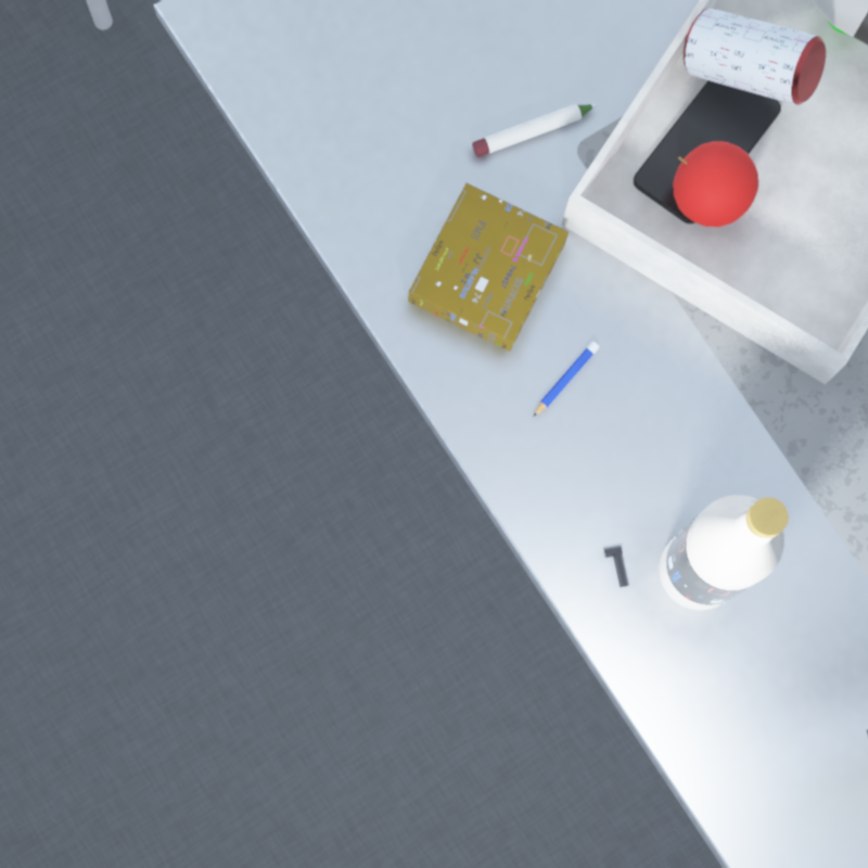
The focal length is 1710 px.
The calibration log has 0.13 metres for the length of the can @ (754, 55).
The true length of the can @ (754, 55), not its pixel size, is 0.13 metres.
